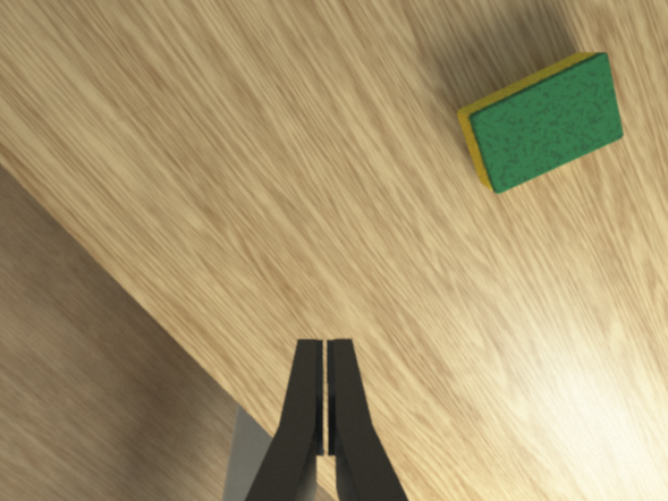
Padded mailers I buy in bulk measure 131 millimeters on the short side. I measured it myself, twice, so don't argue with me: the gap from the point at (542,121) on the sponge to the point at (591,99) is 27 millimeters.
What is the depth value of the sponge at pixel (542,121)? ~248 millimeters.
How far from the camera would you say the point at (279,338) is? ~319 millimeters.
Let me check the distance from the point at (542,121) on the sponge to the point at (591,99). 27 millimeters.
